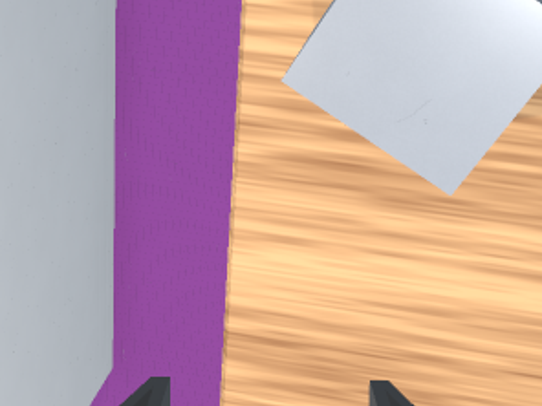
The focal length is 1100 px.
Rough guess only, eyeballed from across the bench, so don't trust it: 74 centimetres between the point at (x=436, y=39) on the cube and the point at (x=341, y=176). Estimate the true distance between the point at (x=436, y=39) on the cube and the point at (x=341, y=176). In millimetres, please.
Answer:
91
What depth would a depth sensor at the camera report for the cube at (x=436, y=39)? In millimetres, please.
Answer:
285
